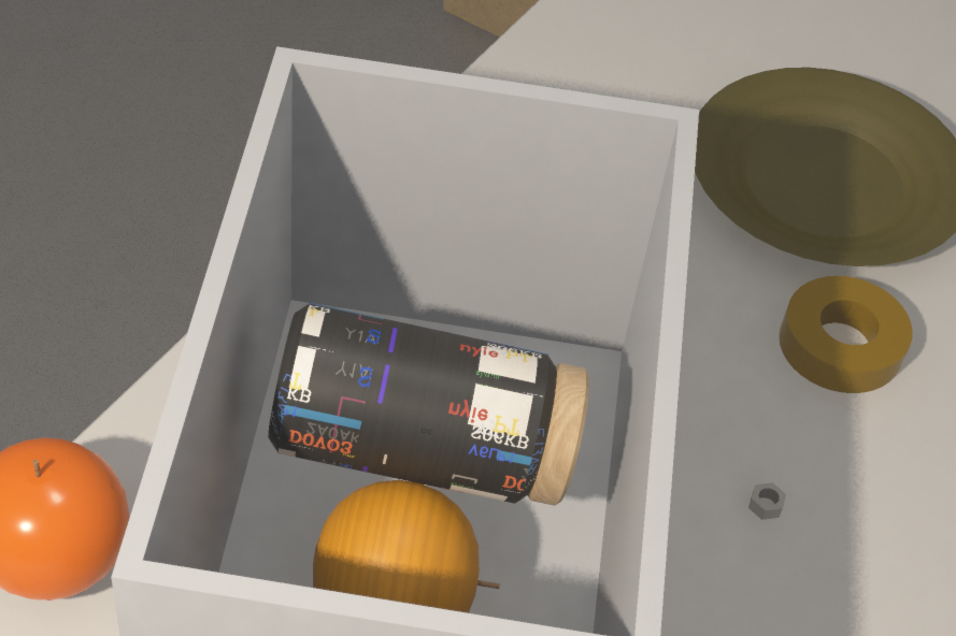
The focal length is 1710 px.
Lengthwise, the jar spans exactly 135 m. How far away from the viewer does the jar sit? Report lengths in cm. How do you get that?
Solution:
135 m can't be right, so I'll go by the picture.
True span ≈ 13.5 cm
Opposite edges: (278, 374), (581, 439)
Apparent span = √((581 − 278)² + (439 − 374)²) = 310 px
Distance = focal length × true span ÷ apparent span = 1710 × 13.5 ÷ 310 = 74.5 cm
